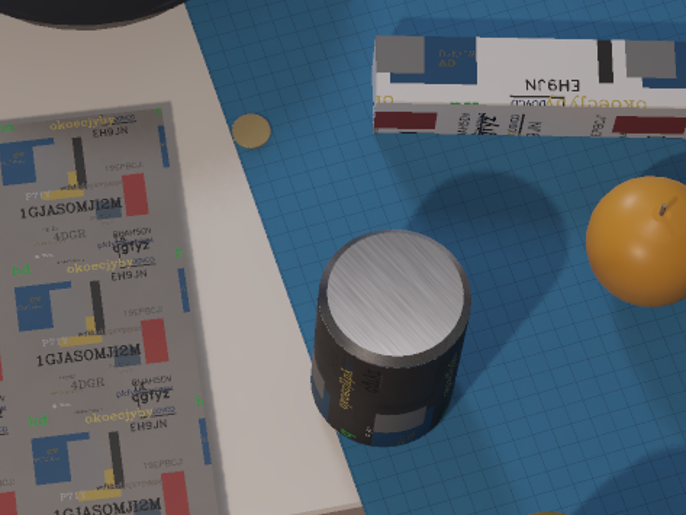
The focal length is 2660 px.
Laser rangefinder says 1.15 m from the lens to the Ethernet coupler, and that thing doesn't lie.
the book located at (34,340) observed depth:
1.37 m.
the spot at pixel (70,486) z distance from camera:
1.34 m.
